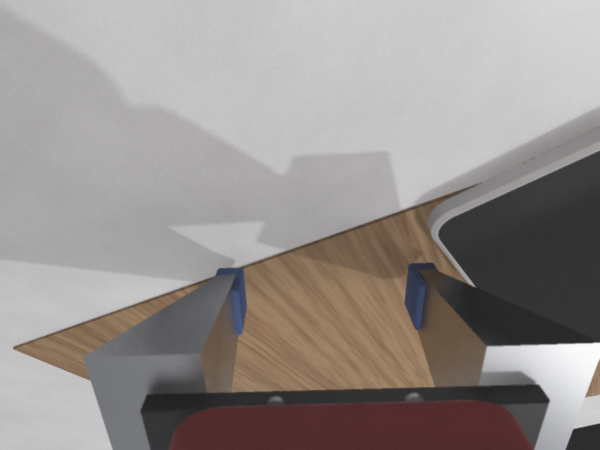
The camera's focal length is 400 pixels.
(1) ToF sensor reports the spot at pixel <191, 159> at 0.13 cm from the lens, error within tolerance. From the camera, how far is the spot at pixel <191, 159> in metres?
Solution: Roughly 0.126 metres. The 0.13 cm figure must have the wrong number or unit.
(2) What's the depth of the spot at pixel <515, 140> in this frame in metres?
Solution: 0.126 metres.
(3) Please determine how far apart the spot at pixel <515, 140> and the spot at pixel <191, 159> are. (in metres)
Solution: 0.102 metres.
